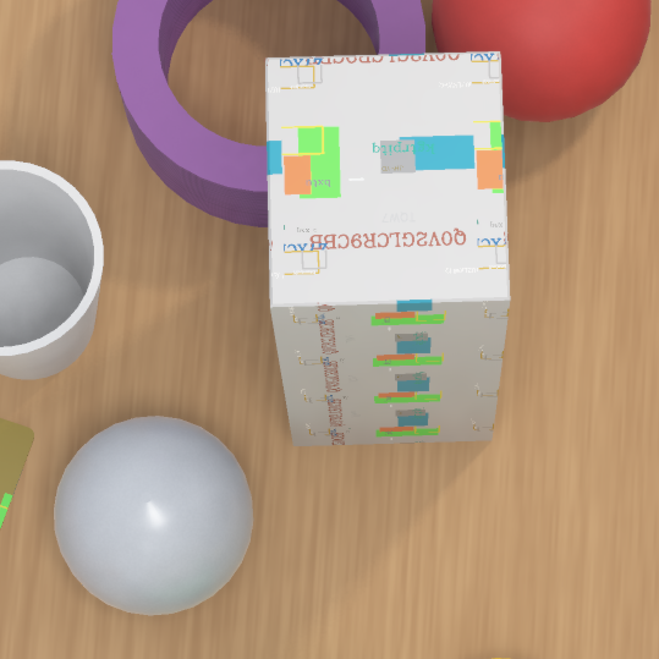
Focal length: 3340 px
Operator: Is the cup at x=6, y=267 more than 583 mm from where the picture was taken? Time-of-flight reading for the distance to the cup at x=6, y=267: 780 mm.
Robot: yes
